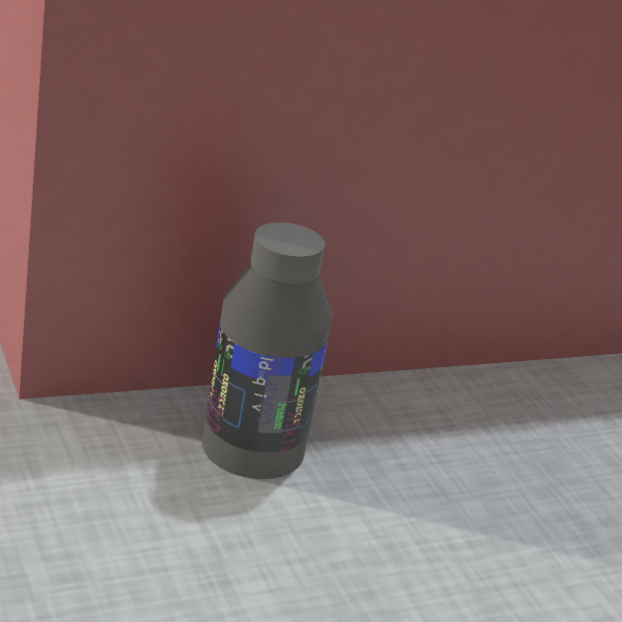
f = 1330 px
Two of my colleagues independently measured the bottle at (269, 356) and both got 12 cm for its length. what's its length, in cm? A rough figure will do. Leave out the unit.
12
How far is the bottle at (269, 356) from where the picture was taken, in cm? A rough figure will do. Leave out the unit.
59
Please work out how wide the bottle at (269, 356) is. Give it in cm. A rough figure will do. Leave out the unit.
5
